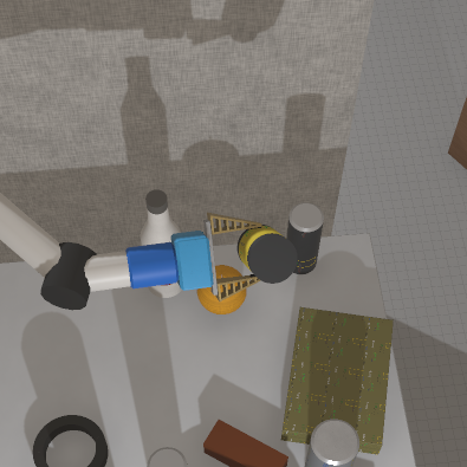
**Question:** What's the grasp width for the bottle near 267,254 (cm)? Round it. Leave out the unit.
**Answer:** 6

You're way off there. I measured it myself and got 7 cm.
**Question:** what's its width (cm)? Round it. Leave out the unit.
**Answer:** 7

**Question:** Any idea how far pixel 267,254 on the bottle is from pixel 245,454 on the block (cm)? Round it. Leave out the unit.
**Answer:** 44

